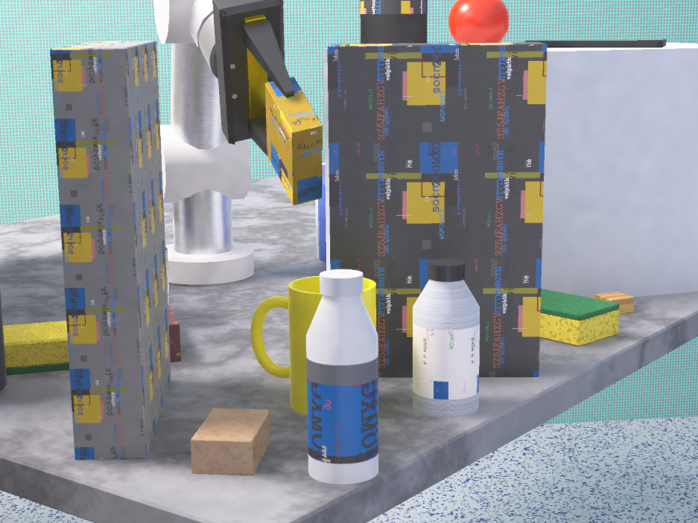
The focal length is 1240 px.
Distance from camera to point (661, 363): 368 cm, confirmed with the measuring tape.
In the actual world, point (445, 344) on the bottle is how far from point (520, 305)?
13 cm

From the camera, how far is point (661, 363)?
The camera is 368 cm from point (661, 363).

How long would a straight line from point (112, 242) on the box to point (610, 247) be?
It comes to 68 cm.

